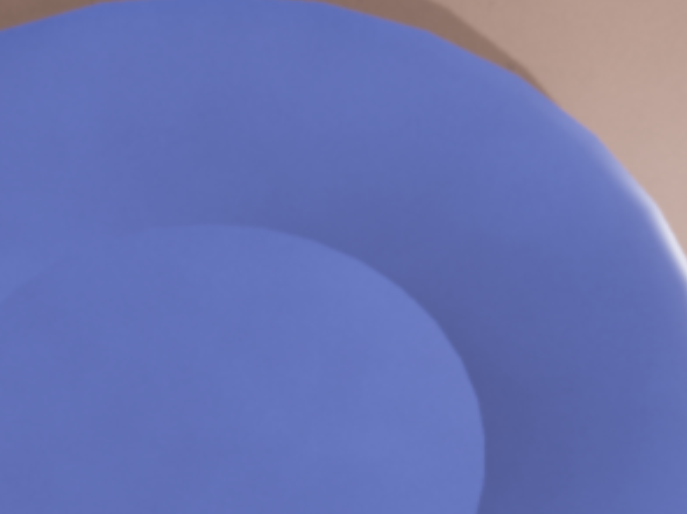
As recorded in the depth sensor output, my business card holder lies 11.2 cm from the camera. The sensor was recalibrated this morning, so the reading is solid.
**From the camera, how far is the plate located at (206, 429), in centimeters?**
approx. 21.4 cm

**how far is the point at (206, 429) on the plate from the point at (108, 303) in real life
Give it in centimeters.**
approx. 3.1 cm

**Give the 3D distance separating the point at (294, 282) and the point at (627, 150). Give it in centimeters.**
approx. 6 cm

